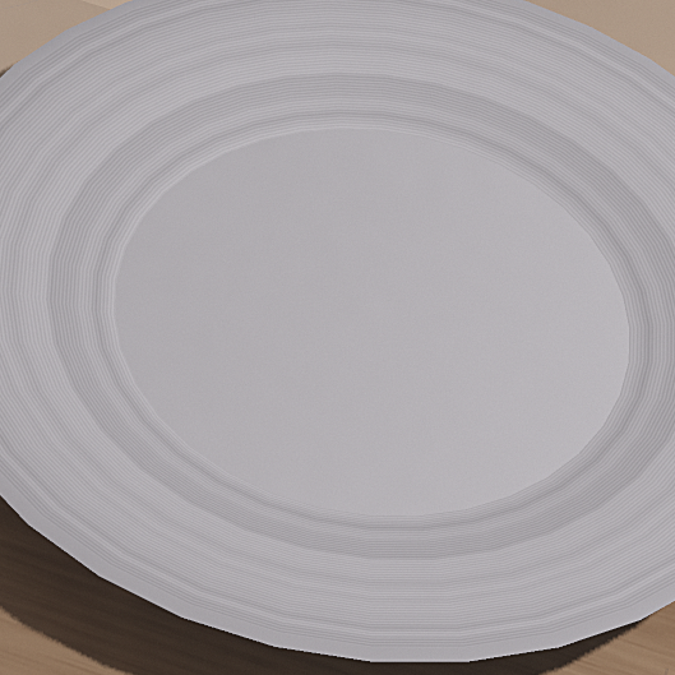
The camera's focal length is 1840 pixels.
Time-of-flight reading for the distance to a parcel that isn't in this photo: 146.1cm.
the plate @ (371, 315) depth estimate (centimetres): 41.9
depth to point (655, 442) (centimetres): 39.6
